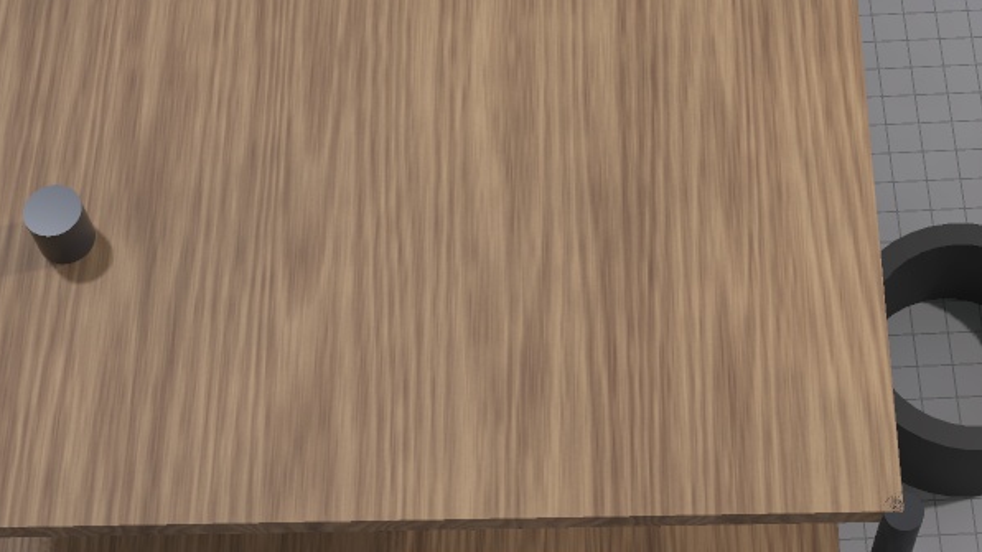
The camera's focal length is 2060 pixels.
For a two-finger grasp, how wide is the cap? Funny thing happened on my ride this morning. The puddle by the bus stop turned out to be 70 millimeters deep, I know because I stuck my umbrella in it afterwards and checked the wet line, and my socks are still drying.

approximately 14 millimeters

